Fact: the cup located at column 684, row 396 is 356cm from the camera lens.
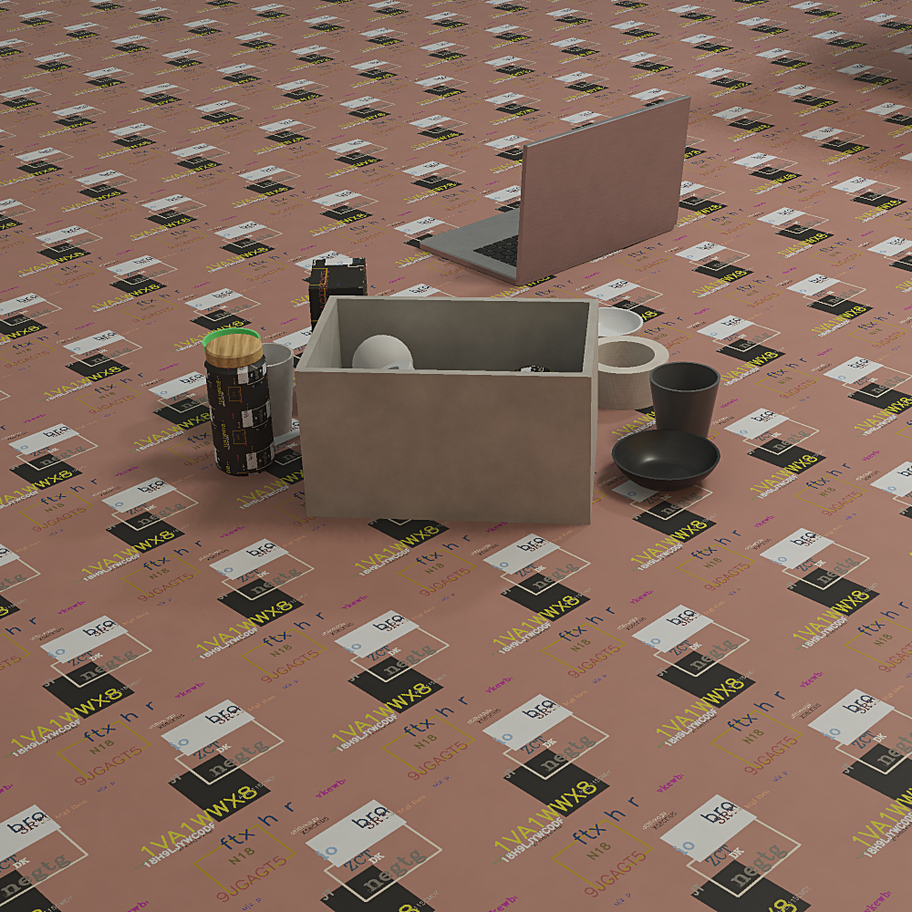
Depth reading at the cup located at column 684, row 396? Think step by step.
Distance from the camera = 356.0 cm (as stated)
There's nothing to calculate: the depth is 356.0 cm.
